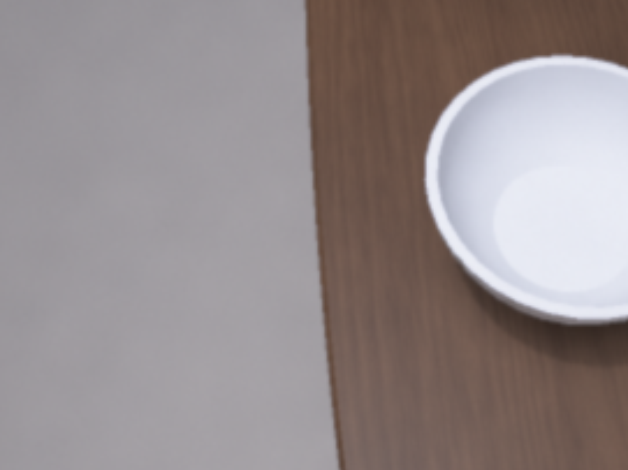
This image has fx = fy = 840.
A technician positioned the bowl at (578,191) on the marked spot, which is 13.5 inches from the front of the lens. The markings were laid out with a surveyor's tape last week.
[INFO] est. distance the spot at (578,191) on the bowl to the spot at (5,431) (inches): 46.5
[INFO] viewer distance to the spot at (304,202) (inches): 56.3
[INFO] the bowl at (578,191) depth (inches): 13.5
